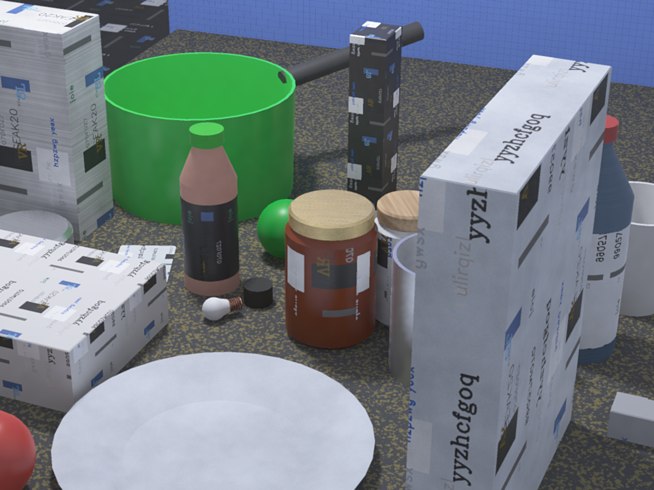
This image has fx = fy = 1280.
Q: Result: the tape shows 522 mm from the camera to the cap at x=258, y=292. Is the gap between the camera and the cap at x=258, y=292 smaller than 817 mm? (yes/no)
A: yes
